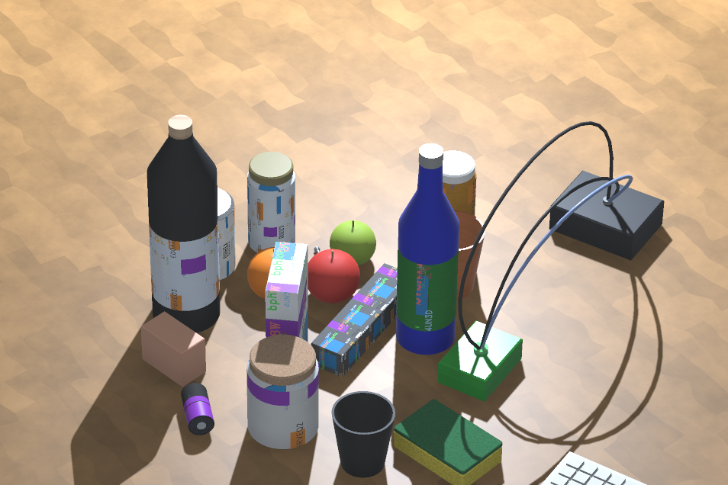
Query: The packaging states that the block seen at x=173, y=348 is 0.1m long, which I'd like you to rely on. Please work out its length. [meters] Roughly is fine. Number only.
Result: 0.1
